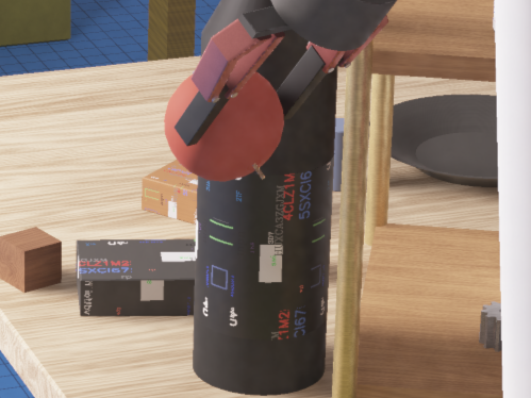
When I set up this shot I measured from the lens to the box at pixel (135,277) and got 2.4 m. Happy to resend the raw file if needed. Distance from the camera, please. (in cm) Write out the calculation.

Distance from the camera = 240.0 cm (given)
There's nothing to calculate: the depth is 240.0 cm.
